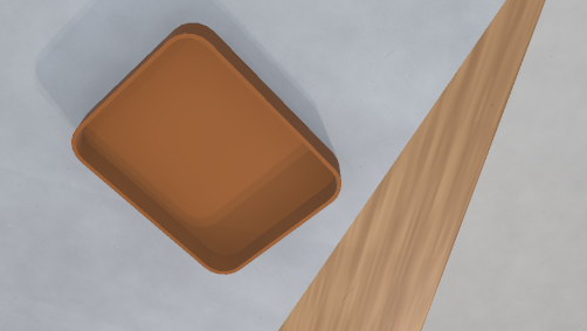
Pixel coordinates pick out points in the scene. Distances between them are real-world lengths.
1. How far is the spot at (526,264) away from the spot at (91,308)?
Close to 1.309 meters.
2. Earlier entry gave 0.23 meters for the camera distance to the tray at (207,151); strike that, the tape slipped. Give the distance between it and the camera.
I'd estimate 0.425 meters.
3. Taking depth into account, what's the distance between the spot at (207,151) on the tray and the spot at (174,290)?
Roughly 0.125 meters.
